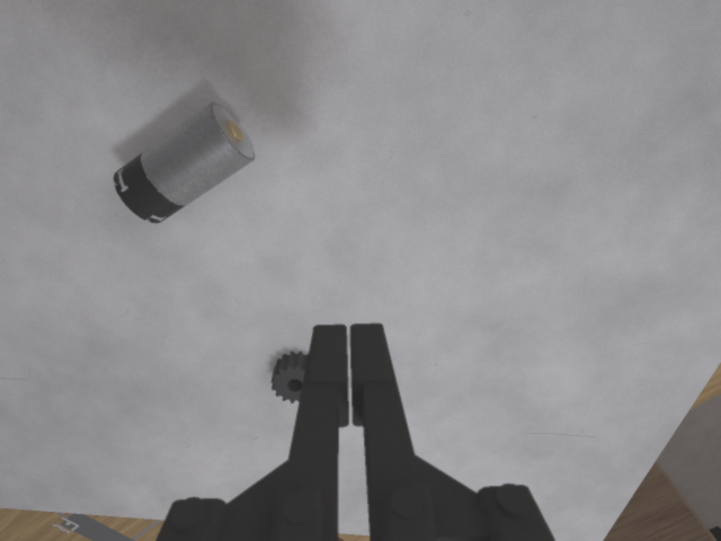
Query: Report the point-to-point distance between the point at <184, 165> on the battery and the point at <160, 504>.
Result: They're about 24.2 centimeters apart.
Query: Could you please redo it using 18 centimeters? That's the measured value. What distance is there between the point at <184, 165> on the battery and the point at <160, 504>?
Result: Straight line: 18 centimeters.
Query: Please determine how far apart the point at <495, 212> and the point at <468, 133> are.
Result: Straight line: 2.9 centimeters.
